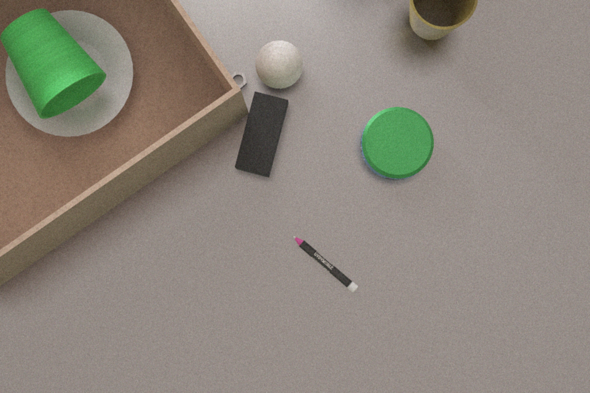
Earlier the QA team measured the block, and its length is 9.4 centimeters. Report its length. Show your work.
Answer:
Physical size ≈ 9.4 cm, as given
There's nothing to calculate: the length is 9.4 cm.
